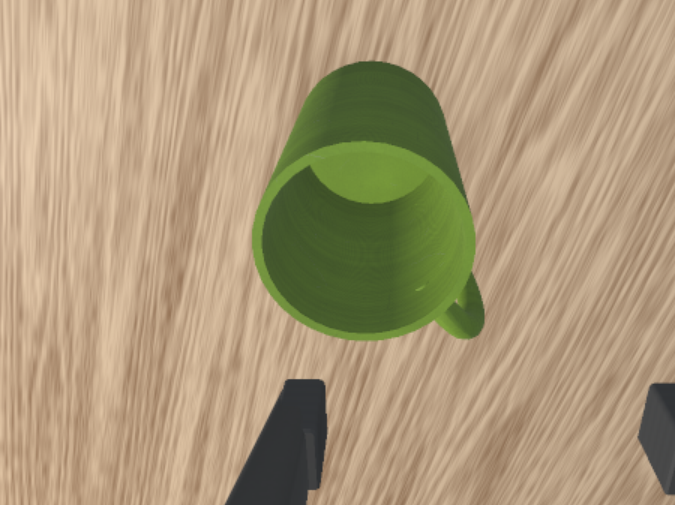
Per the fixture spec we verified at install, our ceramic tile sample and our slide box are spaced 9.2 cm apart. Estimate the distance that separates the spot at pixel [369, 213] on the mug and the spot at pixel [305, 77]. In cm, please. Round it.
7 cm

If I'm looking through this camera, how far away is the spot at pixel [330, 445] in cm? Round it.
38 cm

